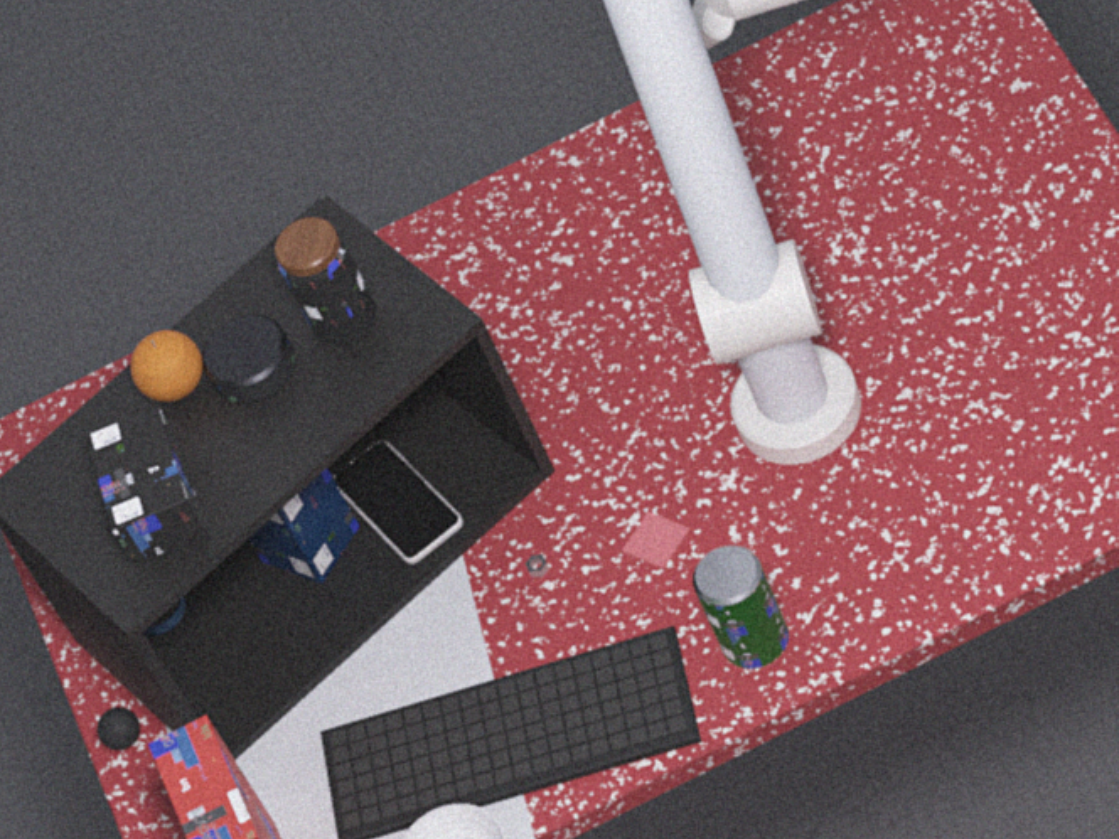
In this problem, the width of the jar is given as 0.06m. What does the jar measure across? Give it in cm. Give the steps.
Real size ~ 6.0 cm (your figure)
There's nothing to calculate: the width is 6.0 cm.
